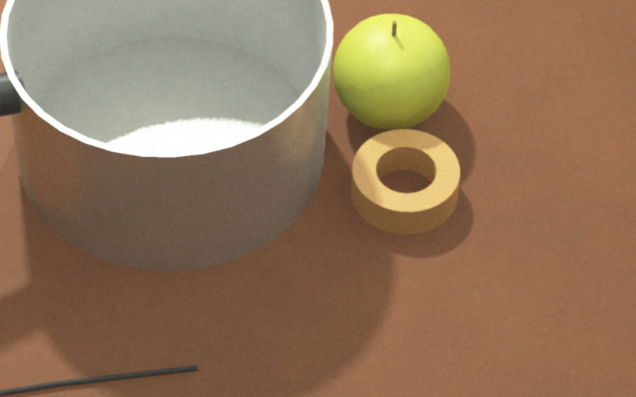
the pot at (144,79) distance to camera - 1.43 m.
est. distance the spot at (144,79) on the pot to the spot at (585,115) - 0.24 m.
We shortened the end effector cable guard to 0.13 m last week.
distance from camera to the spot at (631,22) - 1.47 m.
